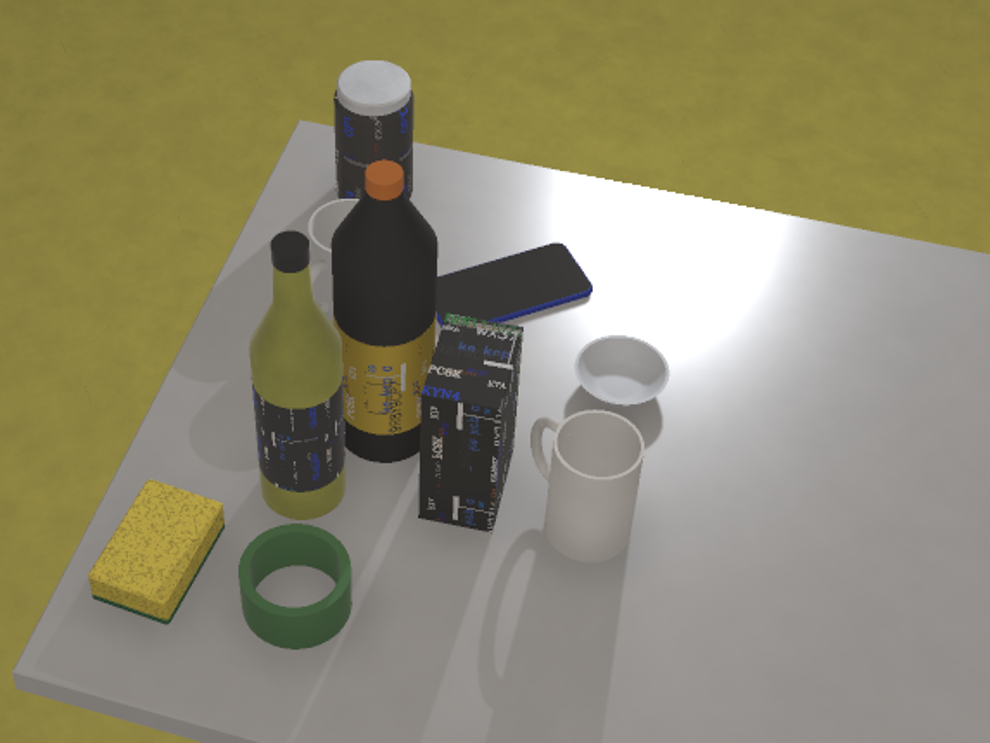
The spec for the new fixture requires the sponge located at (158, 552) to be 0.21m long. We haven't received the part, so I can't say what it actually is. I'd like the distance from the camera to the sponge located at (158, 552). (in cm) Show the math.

Real size ~ 11.6 cm
Endpoints: (123, 609), (189, 493)
Size in pixels = sqrt((189 - 123)**2 + (609 - 493)**2) = 133 px
Focal length ~ 1770 px
Depth = focal length * real size / size in pixels = 1770 * 11.6 / 133 = 154.4 cm
